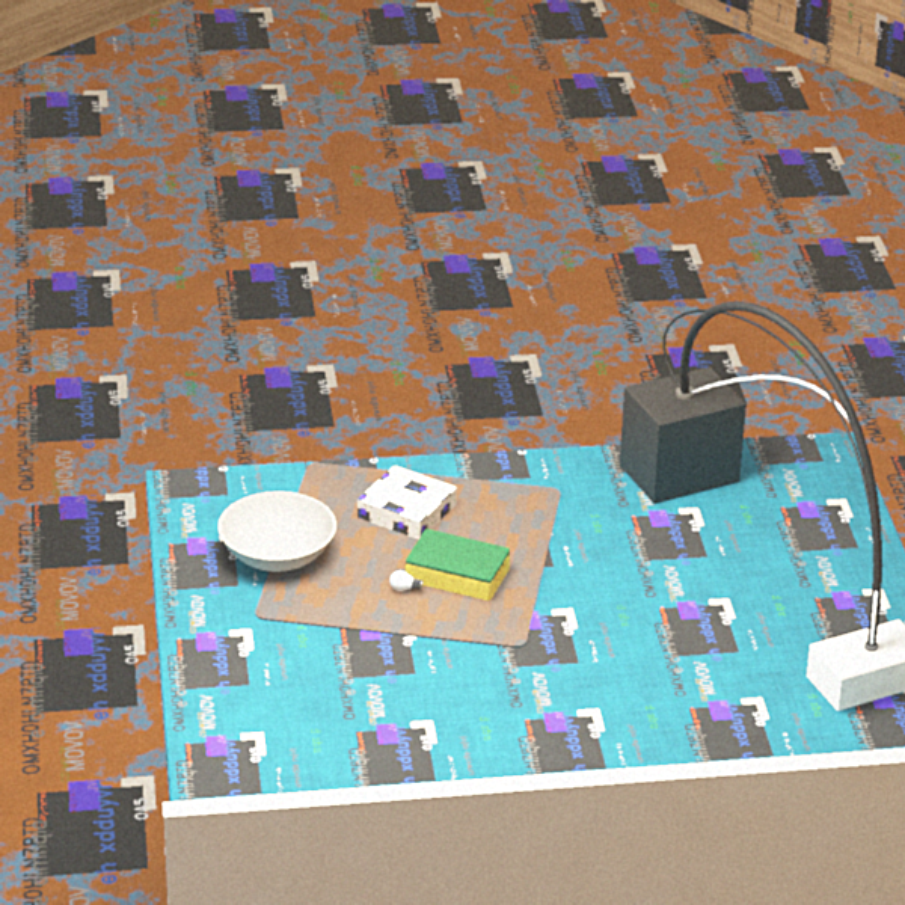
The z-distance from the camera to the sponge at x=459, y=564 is 341 cm.
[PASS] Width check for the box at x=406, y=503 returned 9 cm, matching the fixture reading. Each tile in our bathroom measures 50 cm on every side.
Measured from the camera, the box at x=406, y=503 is 331 cm away.
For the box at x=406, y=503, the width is 9 cm.
